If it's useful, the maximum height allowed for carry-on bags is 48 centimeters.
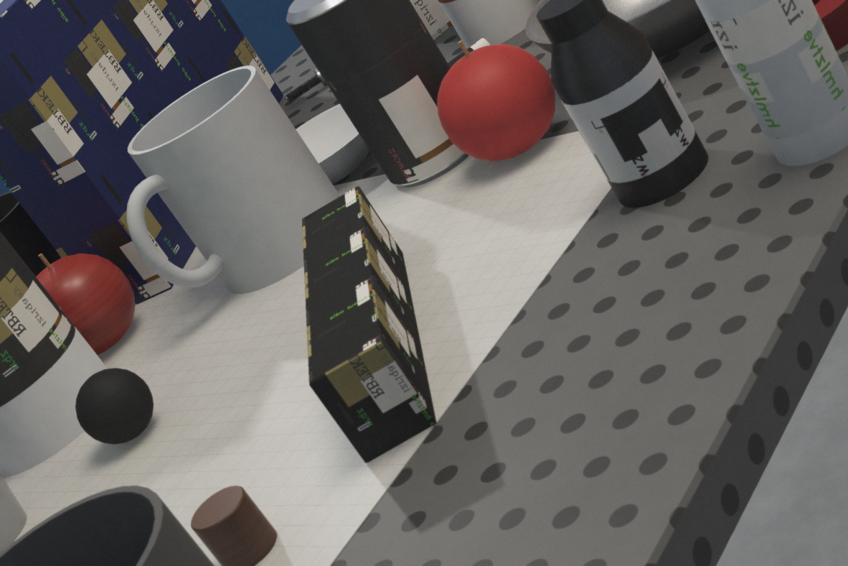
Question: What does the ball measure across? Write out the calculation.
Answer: Depth ~ 80.5 cm
Opposite edges: (84, 382), (144, 429)
Span in the image = sqrt((144 - 84)**2 + (429 - 382)**2) = 76 px
Focal length ~ 1550 px
Physical span = depth * span in the image / focal length = 80.5 * 76 / 1550 = 3.9 cm
